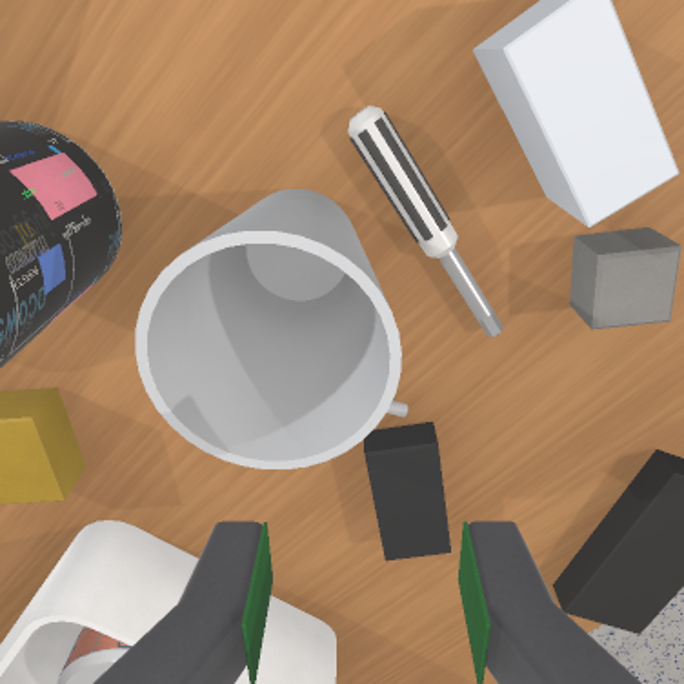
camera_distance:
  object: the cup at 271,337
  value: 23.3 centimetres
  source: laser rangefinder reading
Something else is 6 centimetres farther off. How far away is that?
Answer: 29.3 centimetres
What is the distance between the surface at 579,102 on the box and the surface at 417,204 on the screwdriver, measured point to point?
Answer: 6.7 centimetres
